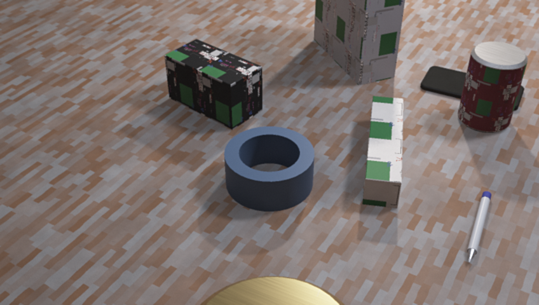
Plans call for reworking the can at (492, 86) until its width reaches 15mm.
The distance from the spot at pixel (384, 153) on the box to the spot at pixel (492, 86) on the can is 188mm.
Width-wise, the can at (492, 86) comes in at 73mm.
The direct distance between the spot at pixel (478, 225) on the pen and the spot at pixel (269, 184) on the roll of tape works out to 248mm.
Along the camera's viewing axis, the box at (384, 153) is 790mm out.
